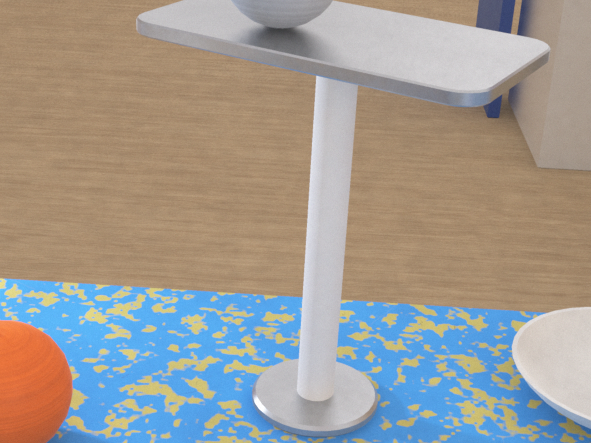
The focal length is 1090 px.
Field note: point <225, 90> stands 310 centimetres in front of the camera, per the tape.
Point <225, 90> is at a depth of 310 centimetres.
